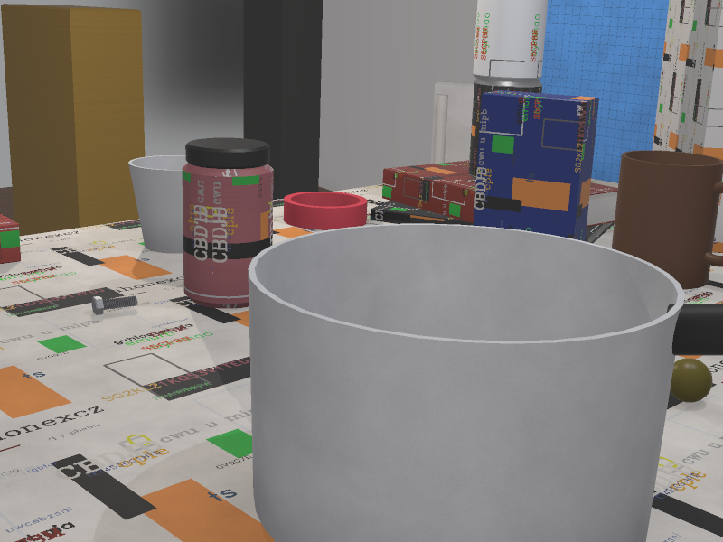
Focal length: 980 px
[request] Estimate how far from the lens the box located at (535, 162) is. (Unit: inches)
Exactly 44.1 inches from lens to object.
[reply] 44.1
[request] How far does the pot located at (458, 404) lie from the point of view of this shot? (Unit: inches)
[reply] 20.3
